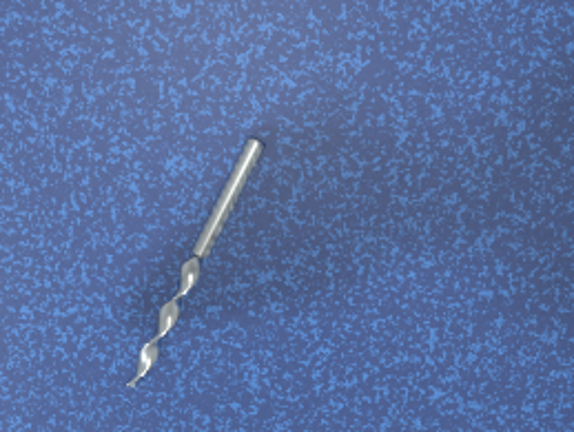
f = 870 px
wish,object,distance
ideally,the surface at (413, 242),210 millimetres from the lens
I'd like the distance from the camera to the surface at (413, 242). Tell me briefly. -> 189 millimetres or so.
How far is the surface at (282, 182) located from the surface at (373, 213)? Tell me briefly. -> Estimated: 21 millimetres.
